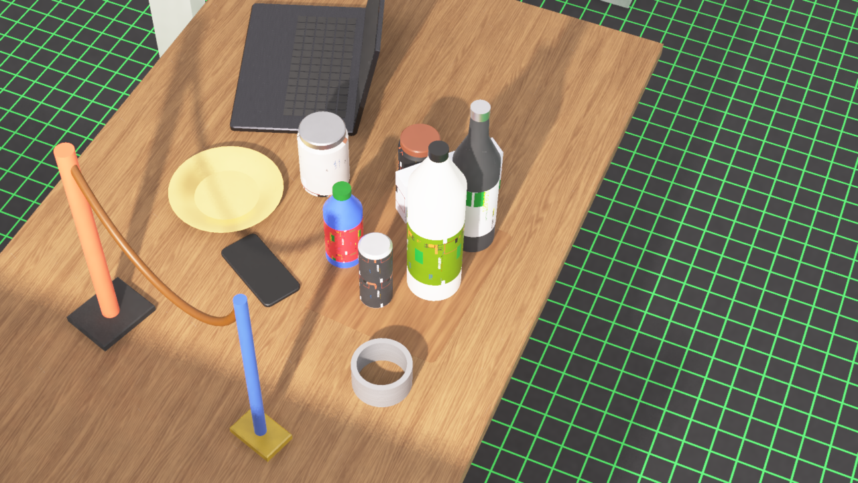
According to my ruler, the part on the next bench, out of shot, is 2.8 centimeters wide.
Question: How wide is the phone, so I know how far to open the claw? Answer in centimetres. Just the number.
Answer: 7

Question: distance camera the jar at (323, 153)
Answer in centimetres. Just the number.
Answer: 213

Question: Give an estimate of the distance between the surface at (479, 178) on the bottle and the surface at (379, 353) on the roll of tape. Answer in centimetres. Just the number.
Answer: 31

